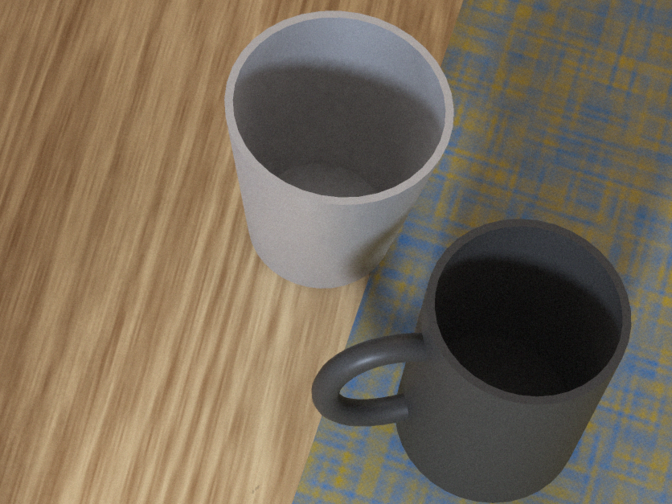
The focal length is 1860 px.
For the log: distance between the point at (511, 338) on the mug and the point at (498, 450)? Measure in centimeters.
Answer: 8
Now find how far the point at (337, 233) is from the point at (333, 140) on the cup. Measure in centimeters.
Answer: 7.6
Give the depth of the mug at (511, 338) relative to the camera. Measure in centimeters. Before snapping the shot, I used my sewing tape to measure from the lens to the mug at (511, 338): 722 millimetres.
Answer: 72.2
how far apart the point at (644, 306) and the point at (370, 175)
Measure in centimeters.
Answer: 12.1
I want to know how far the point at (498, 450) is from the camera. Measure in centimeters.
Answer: 65
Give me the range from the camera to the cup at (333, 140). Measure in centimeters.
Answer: 74.2
